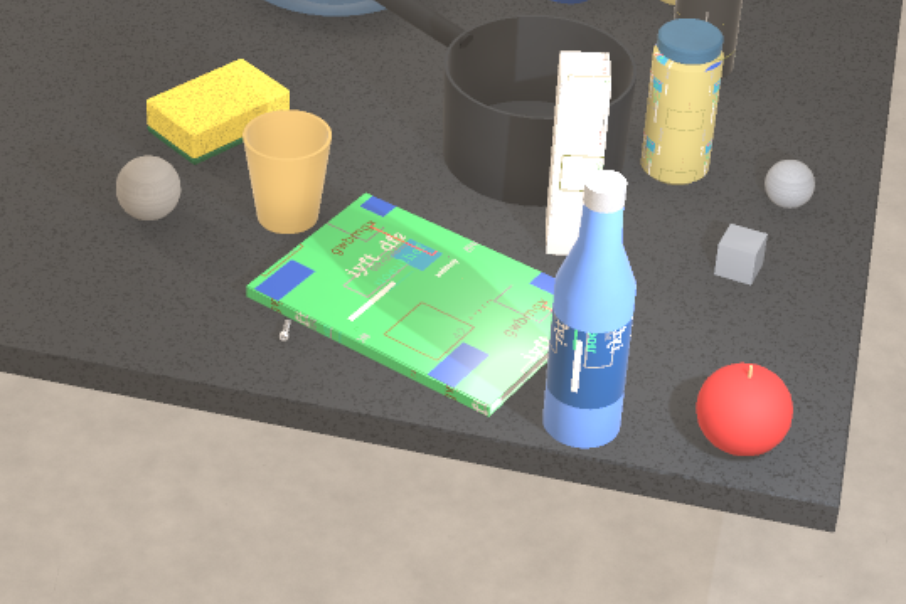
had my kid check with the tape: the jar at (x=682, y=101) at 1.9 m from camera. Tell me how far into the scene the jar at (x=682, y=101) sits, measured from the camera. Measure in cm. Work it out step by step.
Distance ≈ 190.0 cm (from the question)
So the depth is 190.0 cm.
